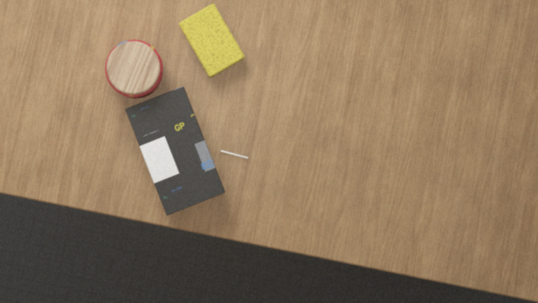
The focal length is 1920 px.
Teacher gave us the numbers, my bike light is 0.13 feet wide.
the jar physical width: 0.3 feet
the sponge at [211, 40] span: 0.3 feet
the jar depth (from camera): 9 feet
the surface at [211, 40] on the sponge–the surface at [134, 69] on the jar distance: 0.4 feet
